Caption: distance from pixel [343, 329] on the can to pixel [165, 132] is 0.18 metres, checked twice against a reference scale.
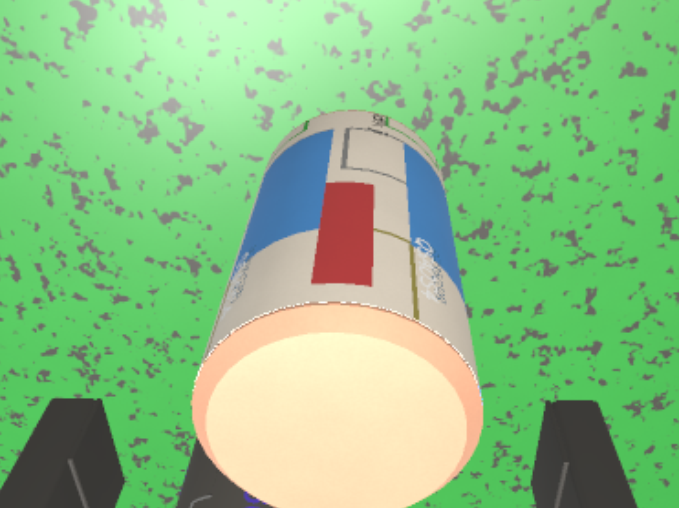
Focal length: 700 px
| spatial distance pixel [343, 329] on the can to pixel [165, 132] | 0.18 metres |
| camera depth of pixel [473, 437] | 0.201 metres |
